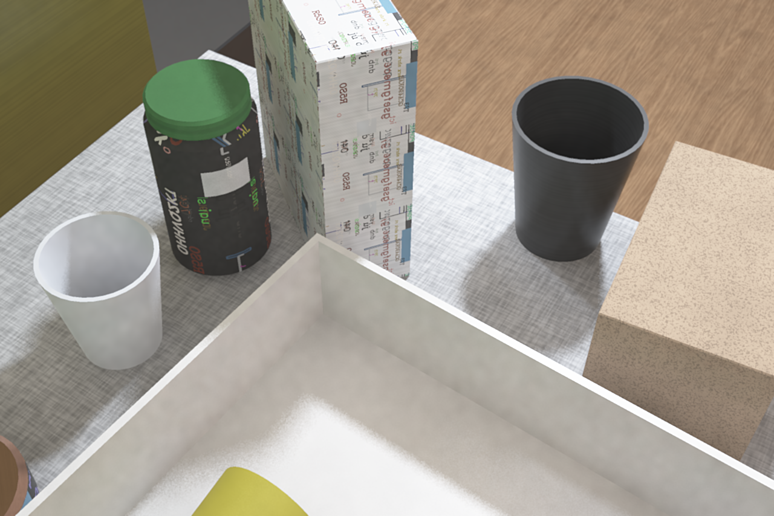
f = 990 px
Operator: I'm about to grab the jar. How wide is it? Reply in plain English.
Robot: For the jar, the width is 2.7 inches.
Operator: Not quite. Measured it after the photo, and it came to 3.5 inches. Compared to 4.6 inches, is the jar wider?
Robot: No.
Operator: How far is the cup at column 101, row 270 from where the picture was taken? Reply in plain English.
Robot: The cup at column 101, row 270 sits 32.6 inches from the camera.
